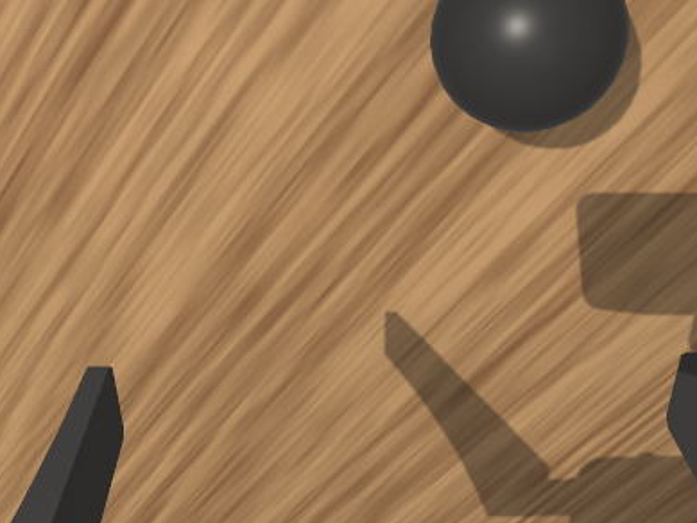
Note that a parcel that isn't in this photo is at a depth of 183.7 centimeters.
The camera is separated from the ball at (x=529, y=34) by 14.3 centimeters.
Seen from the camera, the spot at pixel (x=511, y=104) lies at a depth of 15.2 centimeters.
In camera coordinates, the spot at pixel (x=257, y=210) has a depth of 20.3 centimeters.
